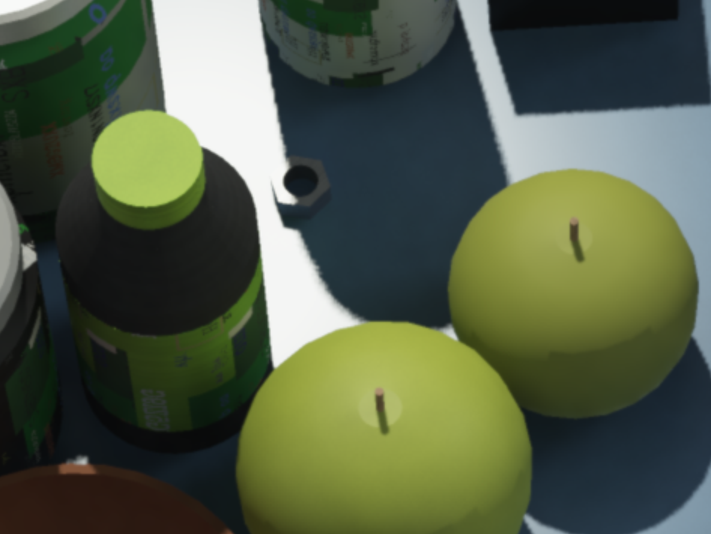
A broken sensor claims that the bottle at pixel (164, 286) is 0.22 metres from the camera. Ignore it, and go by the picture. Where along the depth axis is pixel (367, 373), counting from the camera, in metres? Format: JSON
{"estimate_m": 1.41}

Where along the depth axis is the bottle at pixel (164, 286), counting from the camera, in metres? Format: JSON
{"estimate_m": 1.4}

